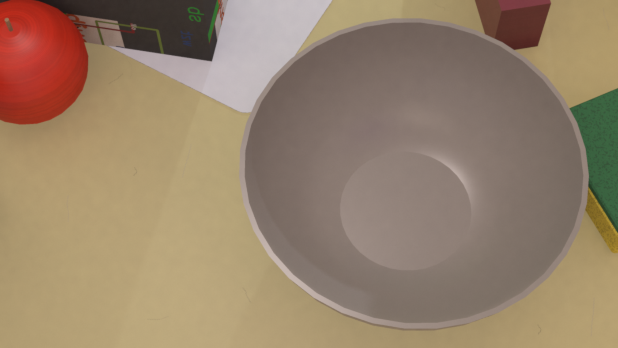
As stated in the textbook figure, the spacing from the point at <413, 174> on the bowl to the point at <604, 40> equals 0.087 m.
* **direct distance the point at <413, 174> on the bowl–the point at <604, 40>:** 0.087 m
